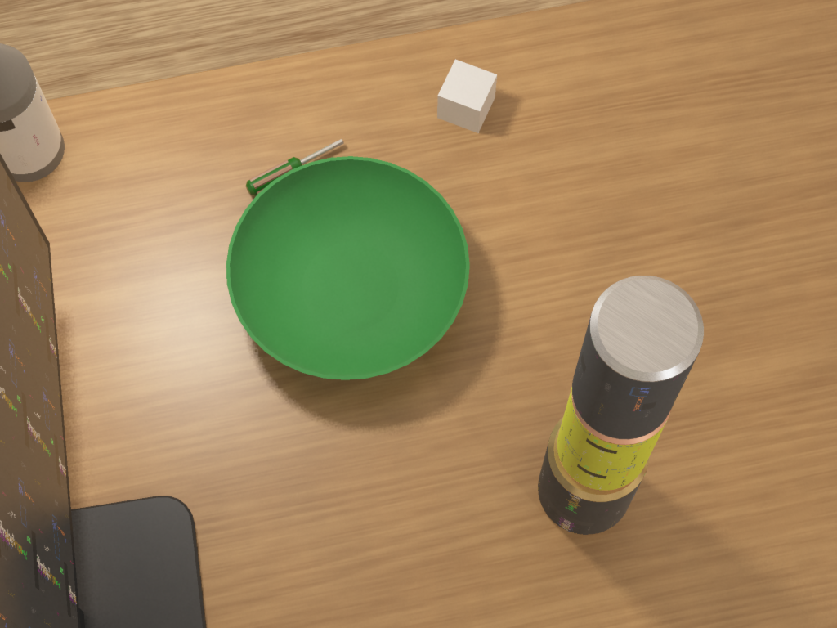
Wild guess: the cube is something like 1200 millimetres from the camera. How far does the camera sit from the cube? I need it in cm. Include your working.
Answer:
Real size ~ 4.4 cm
Endpoints: (442, 87), (491, 105)
Size in pixels = sqrt((491 - 442)**2 + (105 - 87)**2) = 52 px
Focal length ~ 1510 px
Distance = focal length * real size / size in pixels = 1510 * 4.4 / 52 = 127.8 cm
